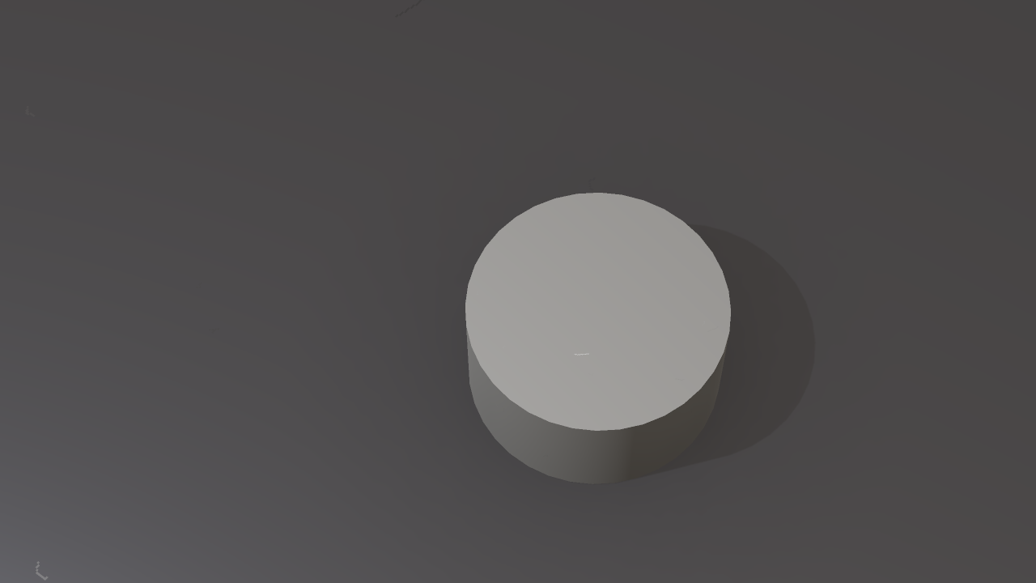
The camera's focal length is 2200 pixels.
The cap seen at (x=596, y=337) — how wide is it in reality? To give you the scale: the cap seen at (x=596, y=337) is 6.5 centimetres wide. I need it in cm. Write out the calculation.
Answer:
Physical span ~ 6.5 cm, as given
Answer: 6.5 cm
